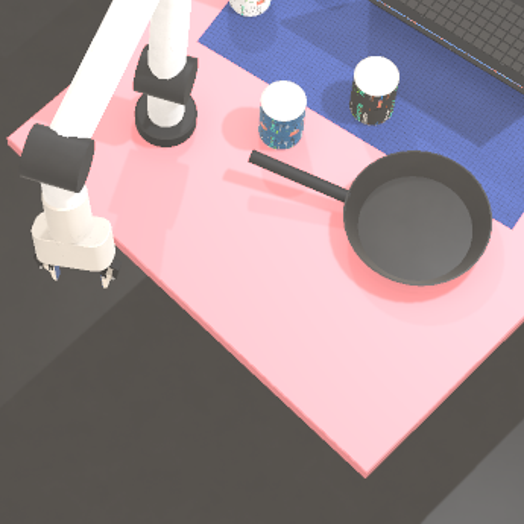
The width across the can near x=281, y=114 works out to 7 centimetres.
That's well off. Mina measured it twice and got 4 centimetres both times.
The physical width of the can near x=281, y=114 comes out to 4 centimetres.
